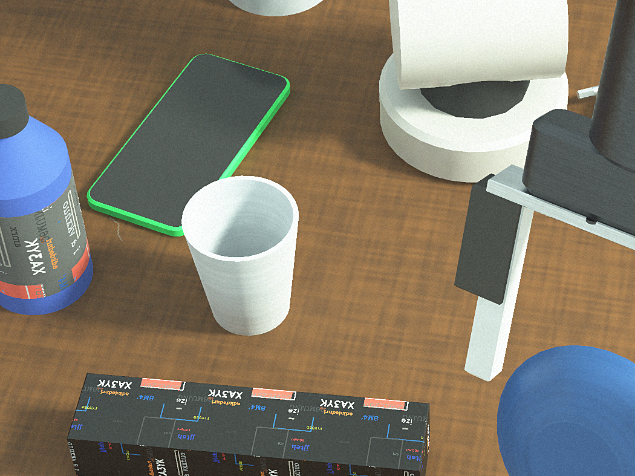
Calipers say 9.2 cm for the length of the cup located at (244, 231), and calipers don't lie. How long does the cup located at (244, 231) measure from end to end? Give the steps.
True size ≈ 9.2 cm (as stated)
So the length is 9.2 cm.
